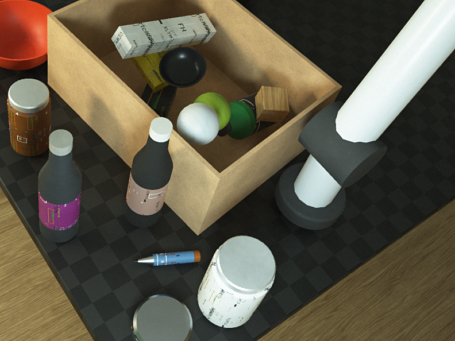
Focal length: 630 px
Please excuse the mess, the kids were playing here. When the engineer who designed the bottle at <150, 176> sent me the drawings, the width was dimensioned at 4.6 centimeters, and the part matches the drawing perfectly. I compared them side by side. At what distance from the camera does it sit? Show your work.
Real span = 4.6 cm, as given
Edge pixels: (131, 168), (170, 176)
Span in pixels = sqrt((170 - 131)^2 + (176 - 168)^2) = 40 px
Distance from the camera = focal length * real span / span in pixels = 630 * 4.6 / 40 = 72.5 cm
